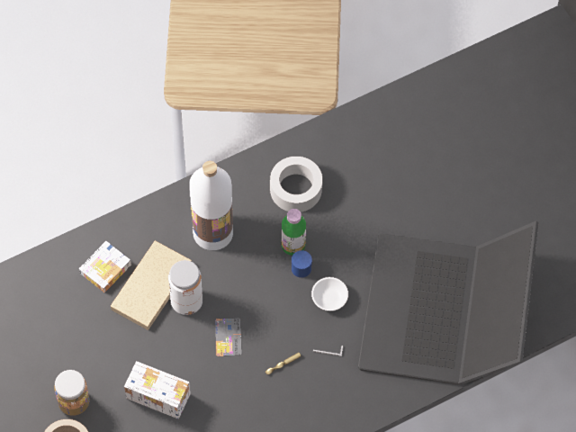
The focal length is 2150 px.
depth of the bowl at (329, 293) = 4.67 m
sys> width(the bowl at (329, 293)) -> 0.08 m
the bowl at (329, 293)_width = 0.08 m
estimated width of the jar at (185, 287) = 0.07 m
